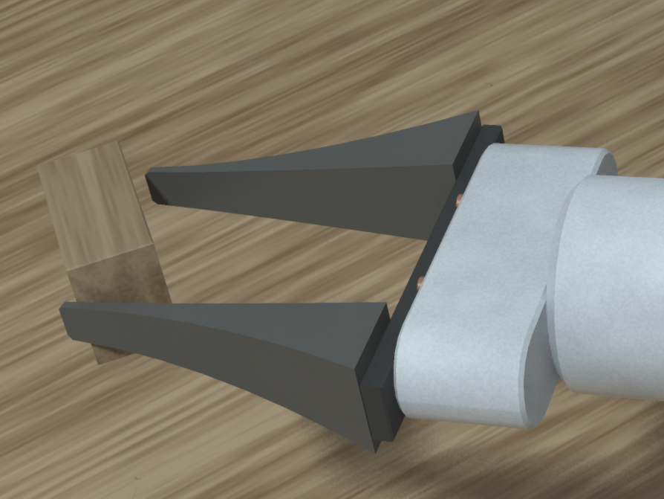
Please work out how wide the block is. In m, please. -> 0.024 meters
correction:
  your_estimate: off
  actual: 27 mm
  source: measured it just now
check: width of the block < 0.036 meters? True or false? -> true
